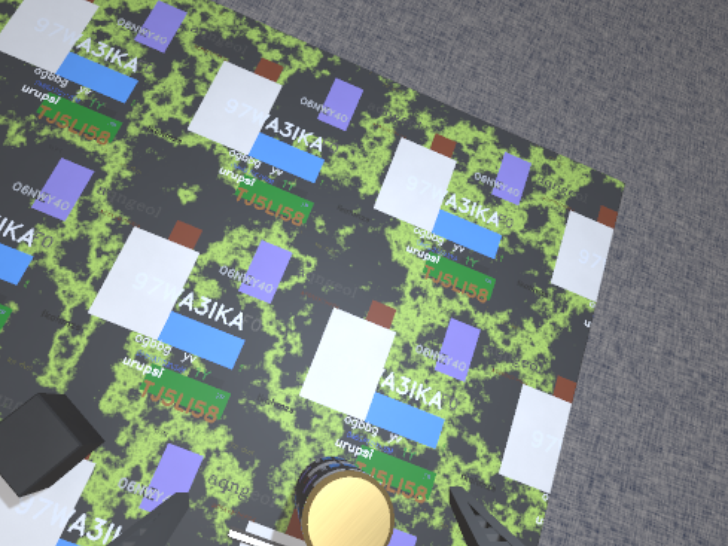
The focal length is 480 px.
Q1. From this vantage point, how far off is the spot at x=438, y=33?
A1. 1816 millimeters.

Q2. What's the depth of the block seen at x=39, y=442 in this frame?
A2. 362 millimeters.

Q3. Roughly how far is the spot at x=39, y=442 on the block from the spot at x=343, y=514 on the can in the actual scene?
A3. 243 millimeters.

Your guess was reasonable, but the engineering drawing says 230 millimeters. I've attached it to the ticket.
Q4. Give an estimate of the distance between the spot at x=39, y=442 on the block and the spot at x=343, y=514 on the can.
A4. 230 millimeters.

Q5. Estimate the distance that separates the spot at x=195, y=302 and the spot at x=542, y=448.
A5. 359 millimeters.

